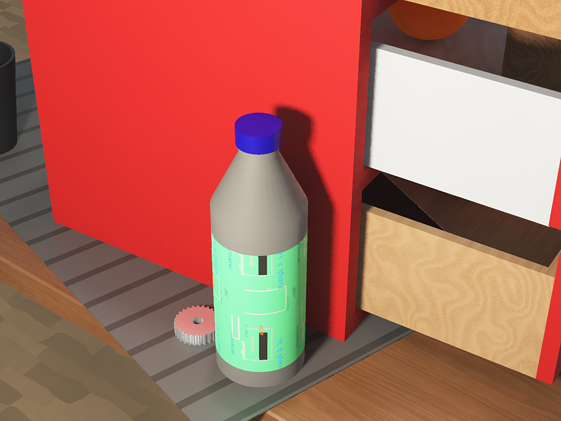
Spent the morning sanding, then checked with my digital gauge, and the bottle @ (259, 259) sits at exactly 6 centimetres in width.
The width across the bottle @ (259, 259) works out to 6 centimetres.
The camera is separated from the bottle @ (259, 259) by 67.1 centimetres.
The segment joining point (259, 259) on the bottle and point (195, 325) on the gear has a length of 12.2 centimetres.
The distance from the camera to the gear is 77.1 centimetres.
